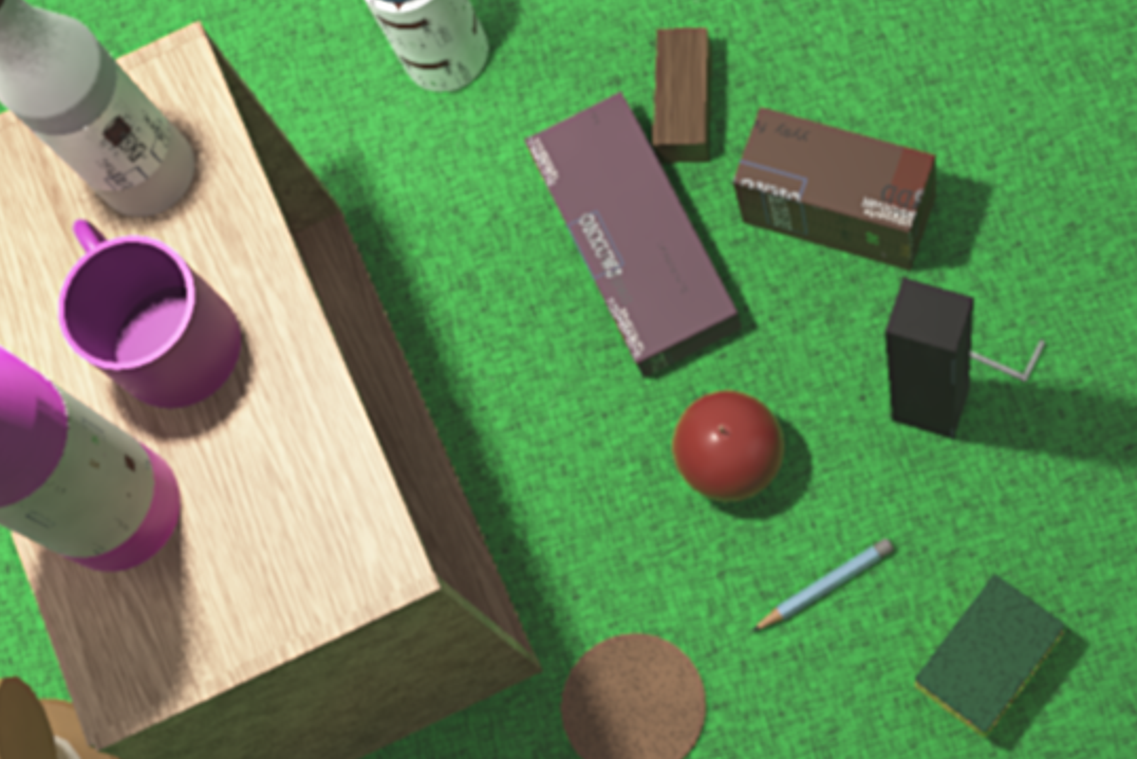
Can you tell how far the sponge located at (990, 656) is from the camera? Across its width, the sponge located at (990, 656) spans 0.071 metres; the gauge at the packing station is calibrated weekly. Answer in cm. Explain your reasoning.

Physical size: about 7.1 cm (from the question)
Edge pixels: (954, 628), (1025, 682)
Apparent size = sqrt((1025 - 954)^2 + (682 - 628)^2) = 89 px
Focal length: about 1950 px
Distance from the camera = focal length * physical size / apparent size = 1950 * 7.1 / 89 = 155.6 cm
